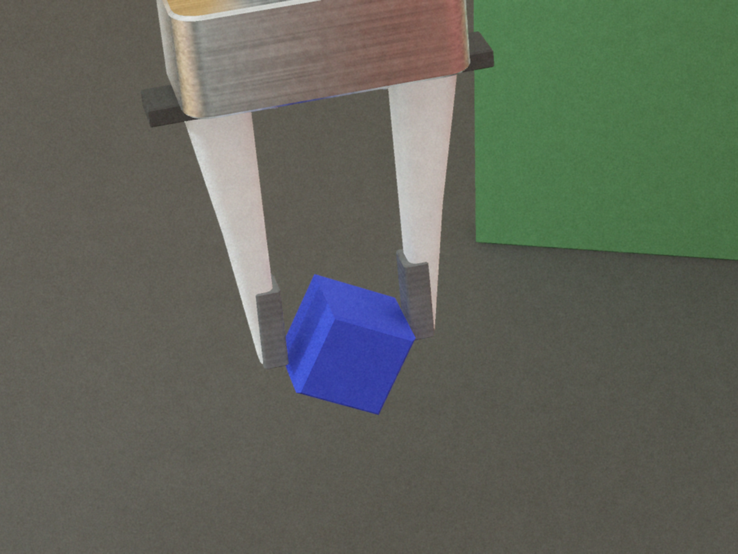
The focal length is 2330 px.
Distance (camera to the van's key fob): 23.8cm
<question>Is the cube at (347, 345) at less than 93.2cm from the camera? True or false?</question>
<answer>true</answer>
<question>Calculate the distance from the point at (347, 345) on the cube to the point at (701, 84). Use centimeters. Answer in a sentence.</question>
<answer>From the point at (347, 345) on the cube to the point at (701, 84) it is 160.2cm.</answer>
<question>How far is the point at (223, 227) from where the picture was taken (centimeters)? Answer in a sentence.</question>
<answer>The distance from the camera to the point at (223, 227) is 72.4cm.</answer>
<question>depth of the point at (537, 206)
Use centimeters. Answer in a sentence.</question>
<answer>The point at (537, 206) sits 240.9cm from the camera.</answer>
